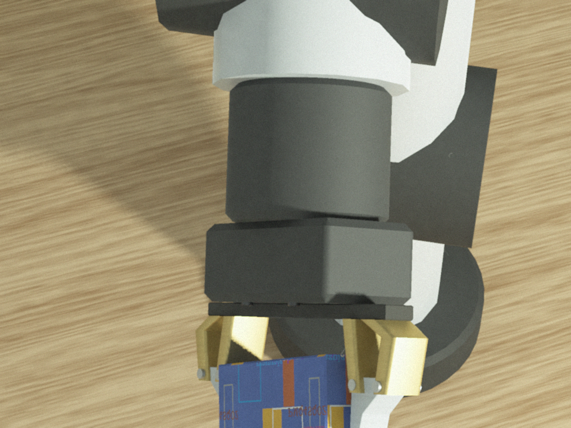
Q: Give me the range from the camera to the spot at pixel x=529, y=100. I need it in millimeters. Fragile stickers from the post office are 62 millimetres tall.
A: ~1297 millimetres
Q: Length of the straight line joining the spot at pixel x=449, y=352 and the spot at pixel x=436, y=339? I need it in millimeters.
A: ~11 millimetres
